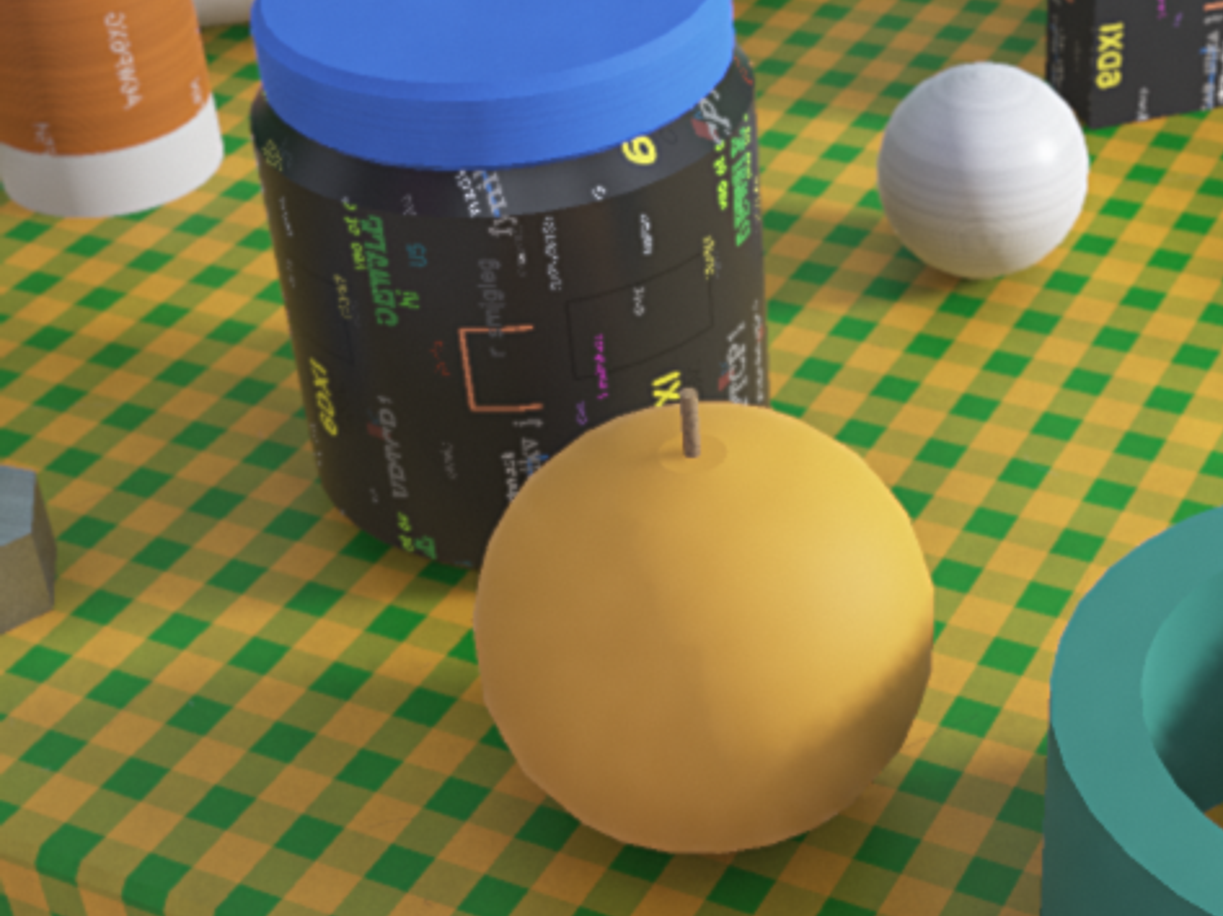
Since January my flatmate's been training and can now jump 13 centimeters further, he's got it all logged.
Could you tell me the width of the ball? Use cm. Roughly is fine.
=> 4 centimeters
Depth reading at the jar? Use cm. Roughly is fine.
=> 37 centimeters
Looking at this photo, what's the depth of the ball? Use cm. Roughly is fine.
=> 46 centimeters
